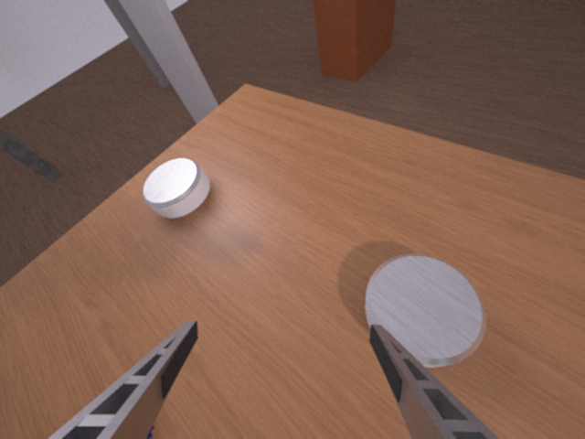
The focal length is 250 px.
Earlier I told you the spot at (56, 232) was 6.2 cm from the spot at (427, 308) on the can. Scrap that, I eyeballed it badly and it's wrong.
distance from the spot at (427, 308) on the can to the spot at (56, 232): 217.6 cm
